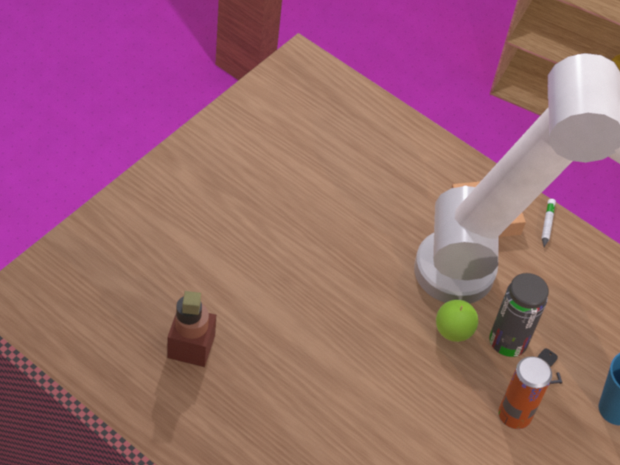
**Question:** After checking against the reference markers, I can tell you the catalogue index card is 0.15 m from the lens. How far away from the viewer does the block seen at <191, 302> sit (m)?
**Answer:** 1.92 m

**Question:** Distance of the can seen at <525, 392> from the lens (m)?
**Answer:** 1.91 m

